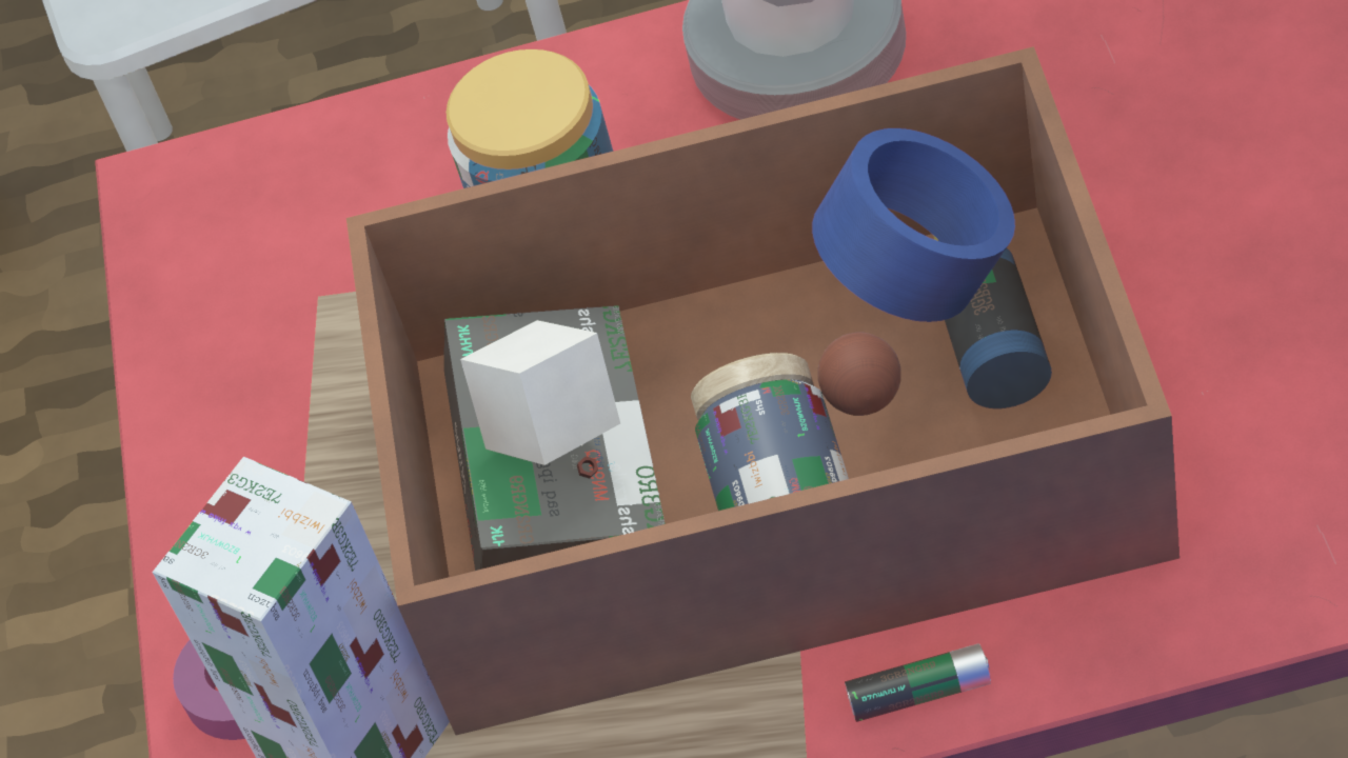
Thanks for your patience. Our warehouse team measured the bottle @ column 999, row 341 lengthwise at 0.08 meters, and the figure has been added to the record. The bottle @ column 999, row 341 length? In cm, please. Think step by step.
Actual size = 8.0 cm (given)
There's nothing to calculate: the length is 8.0 cm.
